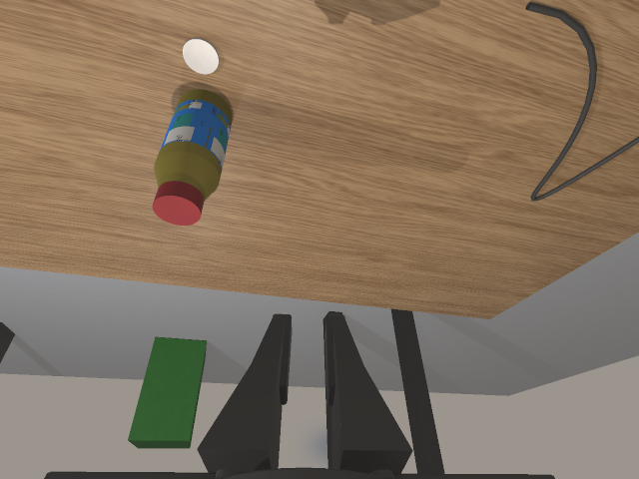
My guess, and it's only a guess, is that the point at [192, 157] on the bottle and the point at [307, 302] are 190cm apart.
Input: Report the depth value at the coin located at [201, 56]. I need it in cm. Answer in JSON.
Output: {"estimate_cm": 24.8}
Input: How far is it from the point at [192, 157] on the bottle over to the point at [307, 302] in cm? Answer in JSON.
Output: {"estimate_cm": 230.9}
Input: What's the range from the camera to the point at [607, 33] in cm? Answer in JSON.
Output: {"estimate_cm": 24.5}
